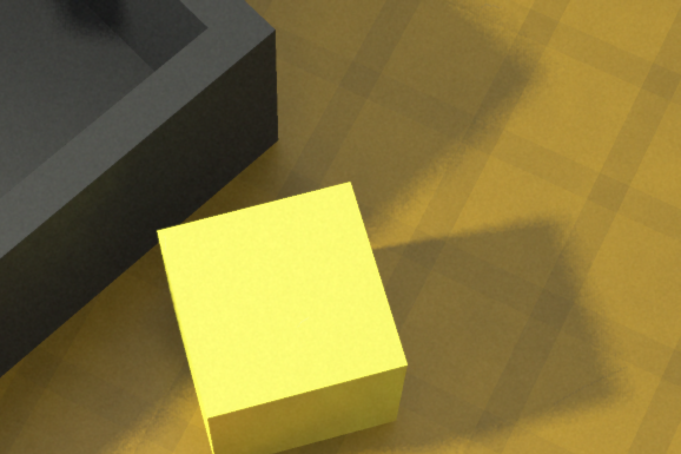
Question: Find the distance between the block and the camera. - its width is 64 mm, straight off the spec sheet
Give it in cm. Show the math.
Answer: Actual span ≈ 6.4 cm (as stated)
Endpoints: (185, 350), (385, 297)
Apparent span = √((385 - 185)² + (350 - 297)²) = 207 px
Focal length ≈ 1670 px
Distance = focal length × actual span / apparent span = 1670 × 6.4 / 207 = 51.6 cm
